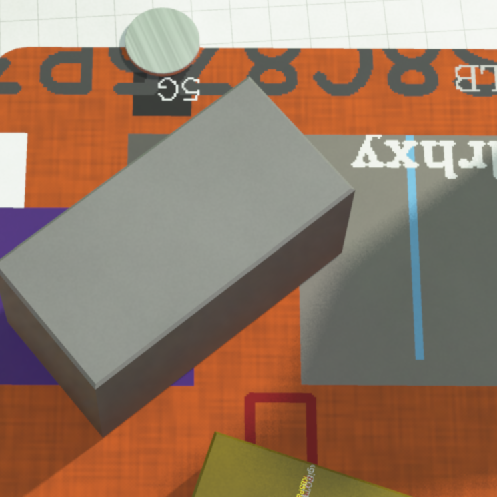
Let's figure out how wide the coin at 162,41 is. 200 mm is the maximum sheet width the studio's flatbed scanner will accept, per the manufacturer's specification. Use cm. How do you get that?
Distance from the camera ≈ 54.1 cm
Edges: (125, 41), (199, 41)
Apparent span = 199 − 125 = 74 px
Focal length ≈ 1780 px
Physical span = distance from the camera × apparent span ÷ focal length = 54.1 × 74 ÷ 1780 = 2.2 cm
